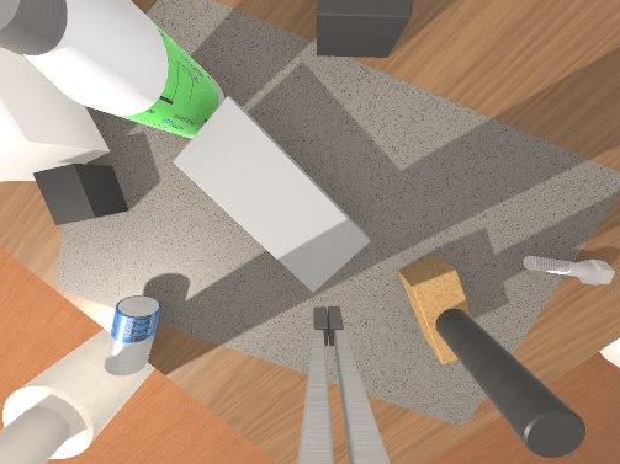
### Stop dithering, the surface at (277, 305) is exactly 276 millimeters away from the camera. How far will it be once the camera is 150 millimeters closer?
126 millimeters

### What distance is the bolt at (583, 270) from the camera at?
238 millimeters

